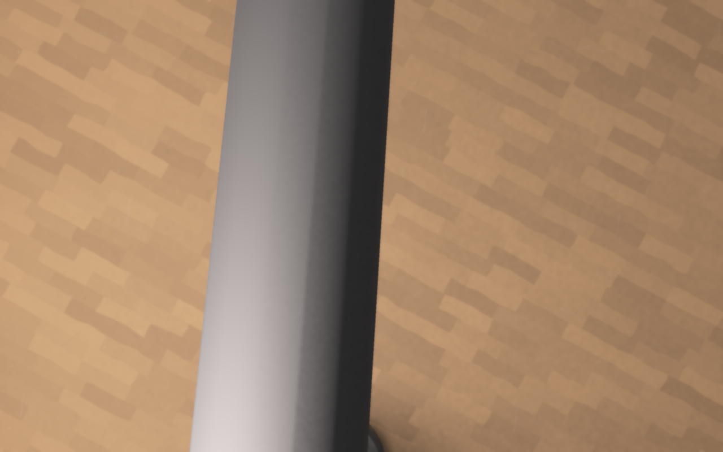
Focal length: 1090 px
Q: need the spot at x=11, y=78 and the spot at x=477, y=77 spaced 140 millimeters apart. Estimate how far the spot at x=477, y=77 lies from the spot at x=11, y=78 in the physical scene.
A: Just about 389 millimeters.
